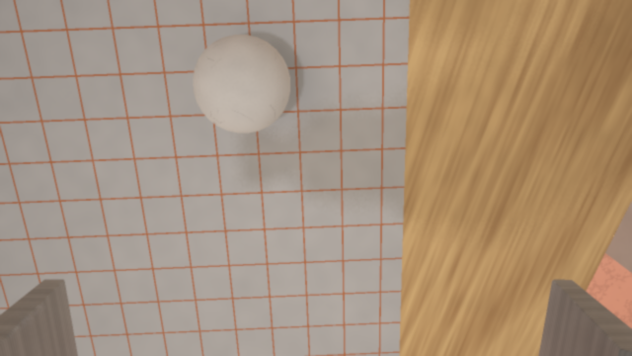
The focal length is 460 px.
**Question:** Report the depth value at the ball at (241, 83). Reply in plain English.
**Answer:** Roughly 0.183 metres.

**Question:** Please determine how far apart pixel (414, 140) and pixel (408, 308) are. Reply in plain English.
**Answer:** That's roughly 0.101 metres.

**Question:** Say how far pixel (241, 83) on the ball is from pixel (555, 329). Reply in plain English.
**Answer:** Just about 0.137 metres.

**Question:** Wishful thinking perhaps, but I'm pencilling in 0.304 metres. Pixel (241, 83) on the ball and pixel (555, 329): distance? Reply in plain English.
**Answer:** Somewhere around 0.137 metres.

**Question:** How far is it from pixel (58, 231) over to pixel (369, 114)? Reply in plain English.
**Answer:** approx 0.178 metres

